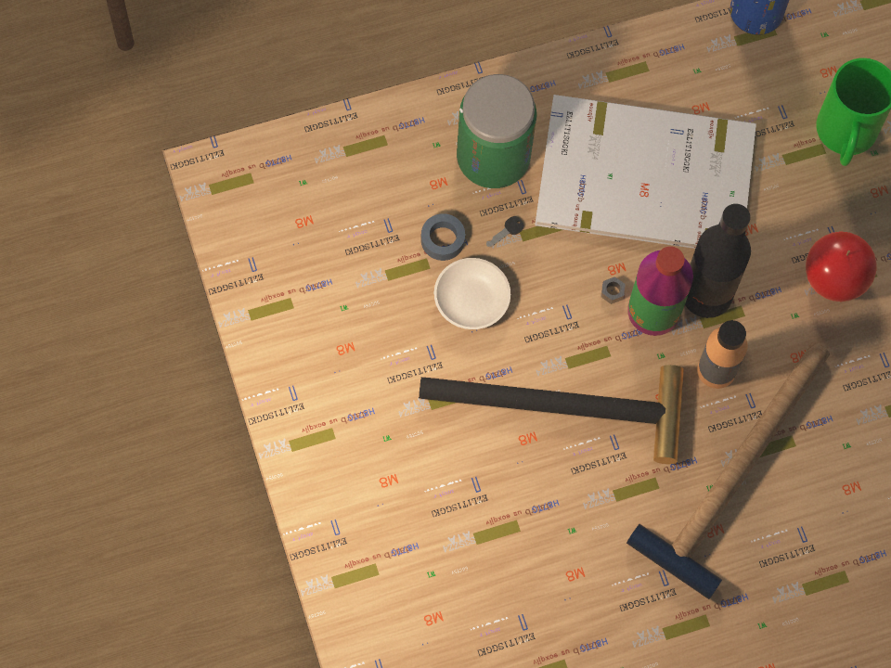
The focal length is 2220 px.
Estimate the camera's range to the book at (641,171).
2.63 metres.
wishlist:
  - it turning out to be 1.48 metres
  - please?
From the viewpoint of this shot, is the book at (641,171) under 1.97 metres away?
No.
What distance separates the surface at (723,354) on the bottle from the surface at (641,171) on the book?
0.28 metres.
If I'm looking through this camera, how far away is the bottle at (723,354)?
2.46 metres.
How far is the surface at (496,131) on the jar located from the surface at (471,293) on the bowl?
0.2 metres.
